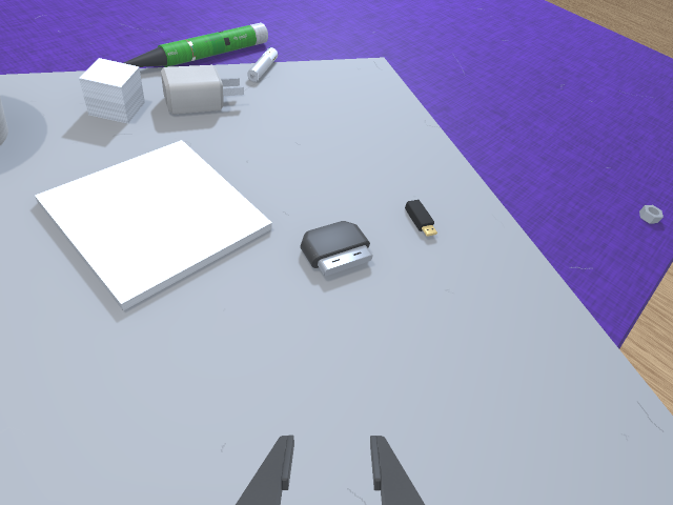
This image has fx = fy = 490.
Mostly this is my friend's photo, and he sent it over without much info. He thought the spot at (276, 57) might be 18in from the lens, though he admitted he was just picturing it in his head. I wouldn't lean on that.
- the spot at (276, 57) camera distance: 17in
